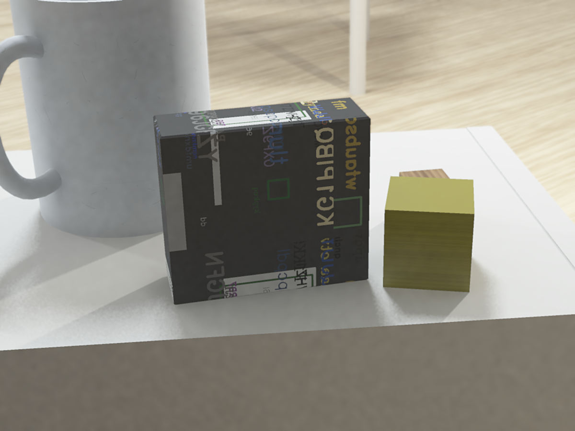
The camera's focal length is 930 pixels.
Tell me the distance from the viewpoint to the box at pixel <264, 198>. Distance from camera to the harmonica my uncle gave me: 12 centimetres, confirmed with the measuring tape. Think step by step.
Real span ~ 8.7 cm
Endpoints: (161, 210), (369, 191)
Span in the image = sqrt((369 - 161)**2 + (210 - 191)**2) = 209 px
Distance = focal length * real span / span in the image = 930 * 8.7 / 209 = 38.7 cm
